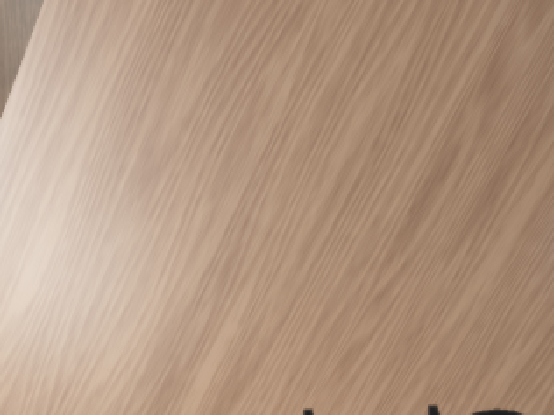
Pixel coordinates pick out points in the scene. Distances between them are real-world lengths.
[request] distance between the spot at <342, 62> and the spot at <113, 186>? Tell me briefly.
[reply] 102 millimetres
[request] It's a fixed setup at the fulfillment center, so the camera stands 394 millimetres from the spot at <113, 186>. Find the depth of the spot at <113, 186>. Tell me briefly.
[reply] I'll go with the given 394 millimetres.
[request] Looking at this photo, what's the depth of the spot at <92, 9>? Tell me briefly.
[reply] It's 373 millimetres away.
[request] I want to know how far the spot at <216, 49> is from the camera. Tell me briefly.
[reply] It's 378 millimetres away.
